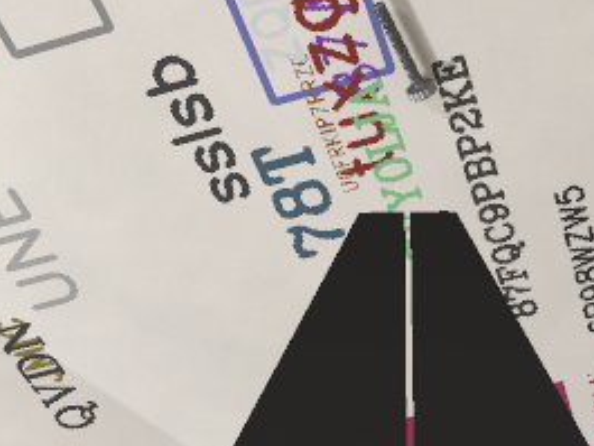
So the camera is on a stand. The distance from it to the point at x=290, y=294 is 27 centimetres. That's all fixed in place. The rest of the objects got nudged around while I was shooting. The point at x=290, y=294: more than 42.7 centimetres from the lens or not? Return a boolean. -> False
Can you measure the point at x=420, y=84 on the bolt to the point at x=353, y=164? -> Straight line: 3.6 centimetres.
